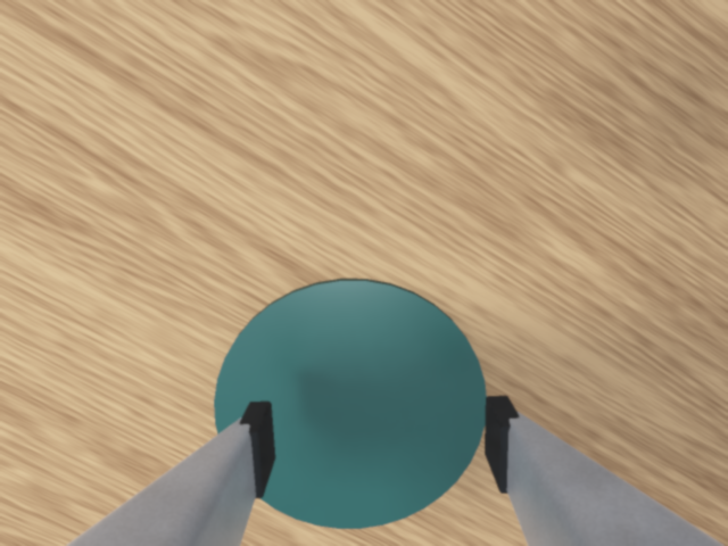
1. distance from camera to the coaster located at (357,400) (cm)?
19 cm
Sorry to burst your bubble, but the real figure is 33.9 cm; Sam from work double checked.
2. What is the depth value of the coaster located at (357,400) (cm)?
33.9 cm
